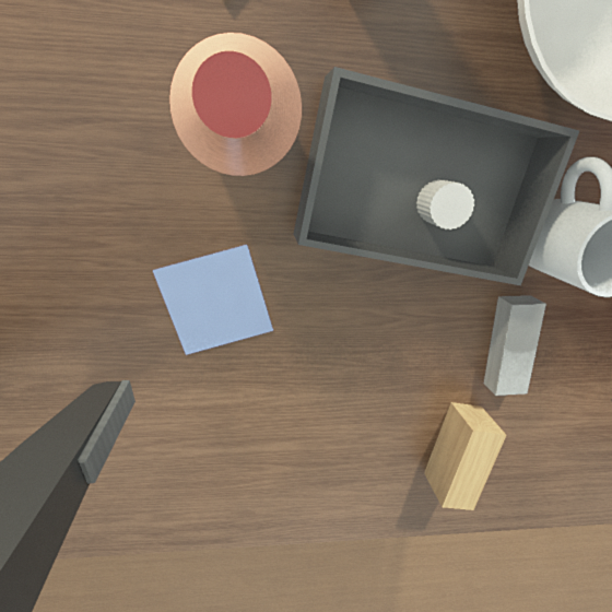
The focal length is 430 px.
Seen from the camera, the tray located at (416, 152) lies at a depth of 352 mm.
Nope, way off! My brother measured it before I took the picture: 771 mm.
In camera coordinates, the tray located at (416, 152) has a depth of 771 mm.
